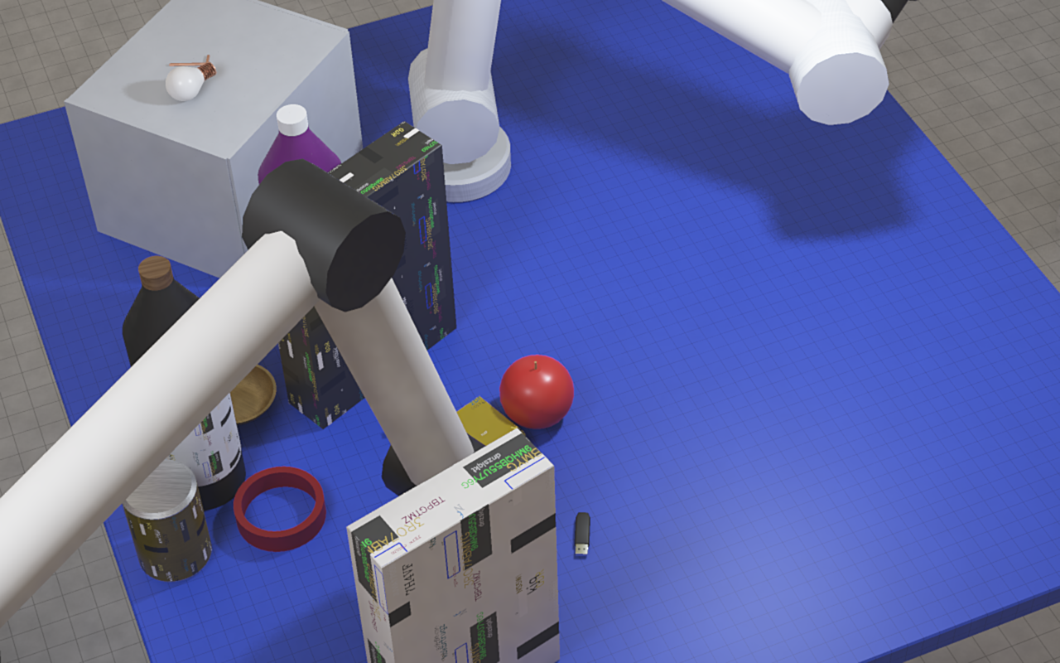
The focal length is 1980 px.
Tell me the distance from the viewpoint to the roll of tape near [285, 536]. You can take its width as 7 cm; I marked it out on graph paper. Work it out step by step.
Actual size = 7.0 cm (given)
Edge pixels: (235, 518), (324, 500)
Apparent size = √((324 − 235)² + (518 − 500)²) = 91 px
Depth = focal length × actual size ÷ apparent size = 1980 × 7.0 ÷ 91 = 152.3 cm
